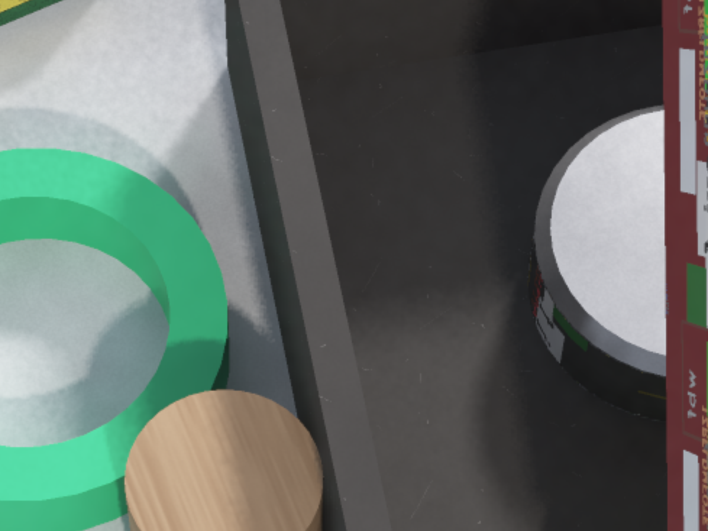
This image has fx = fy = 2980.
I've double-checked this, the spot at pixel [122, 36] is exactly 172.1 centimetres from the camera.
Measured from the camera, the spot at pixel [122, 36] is 172.1 centimetres away.
